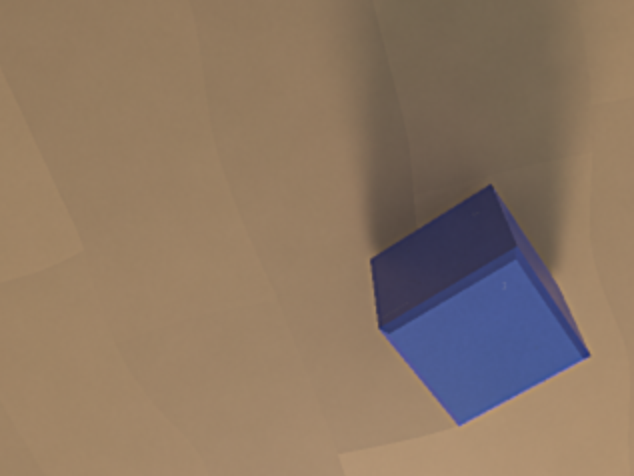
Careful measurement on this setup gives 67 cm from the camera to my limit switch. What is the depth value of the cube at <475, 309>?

About 17.2 cm.

